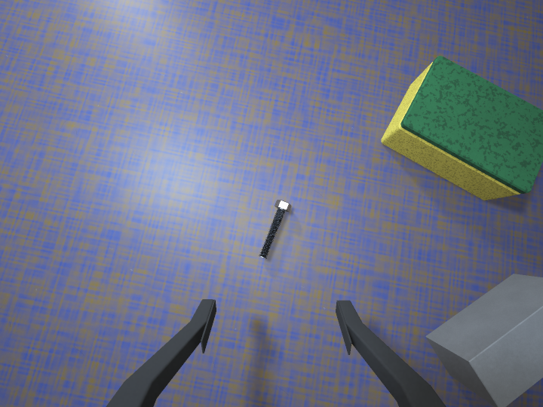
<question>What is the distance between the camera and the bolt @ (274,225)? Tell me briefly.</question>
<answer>Around 214 millimetres.</answer>
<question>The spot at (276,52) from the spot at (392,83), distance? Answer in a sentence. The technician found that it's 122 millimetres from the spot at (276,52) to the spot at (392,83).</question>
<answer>I get 122 millimetres.</answer>
